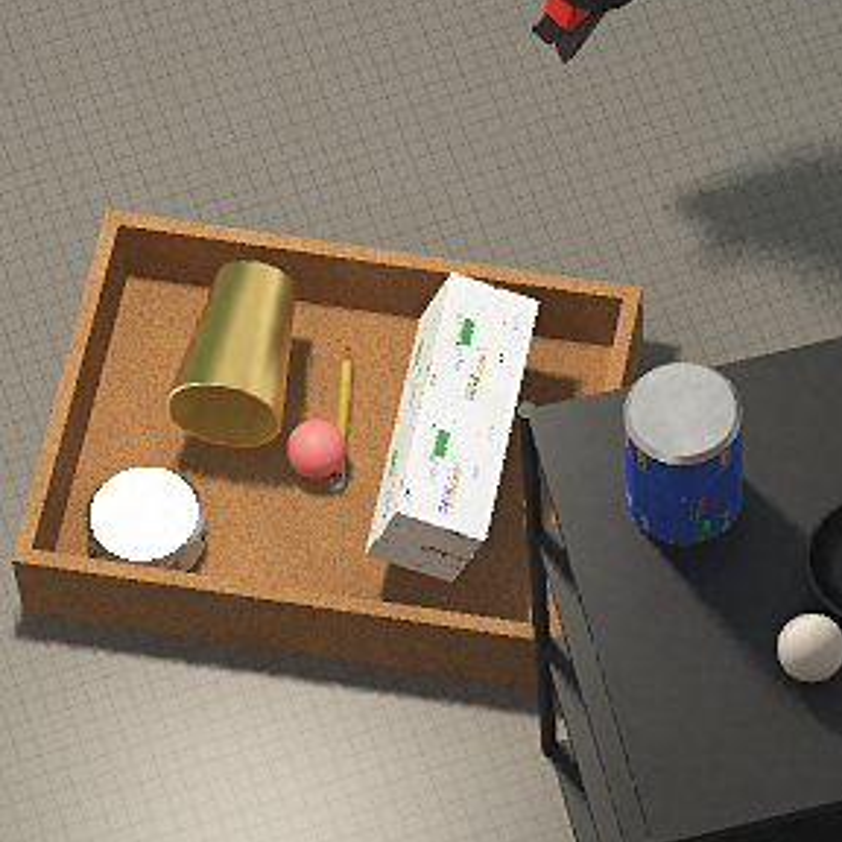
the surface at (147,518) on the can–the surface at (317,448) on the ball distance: 13 cm
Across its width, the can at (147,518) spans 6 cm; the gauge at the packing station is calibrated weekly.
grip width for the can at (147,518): 6 cm
